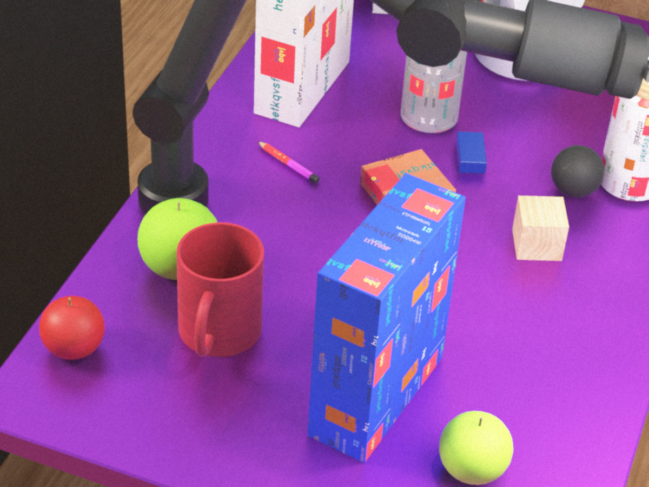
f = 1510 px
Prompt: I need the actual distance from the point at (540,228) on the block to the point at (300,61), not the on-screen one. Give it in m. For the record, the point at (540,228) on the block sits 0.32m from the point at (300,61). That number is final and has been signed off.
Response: 0.32

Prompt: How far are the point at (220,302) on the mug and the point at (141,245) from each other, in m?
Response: 0.13

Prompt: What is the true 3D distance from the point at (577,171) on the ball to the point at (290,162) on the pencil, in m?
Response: 0.3

